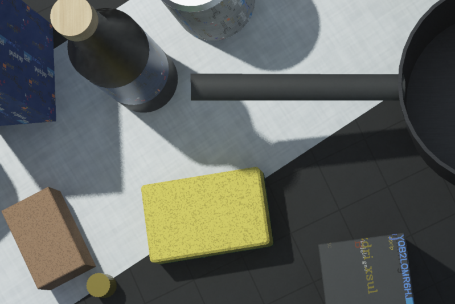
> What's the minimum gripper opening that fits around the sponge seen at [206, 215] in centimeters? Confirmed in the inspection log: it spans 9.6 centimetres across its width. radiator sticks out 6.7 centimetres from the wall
The answer is 9.6 centimetres.
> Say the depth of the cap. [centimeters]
146.1 centimetres from the camera.
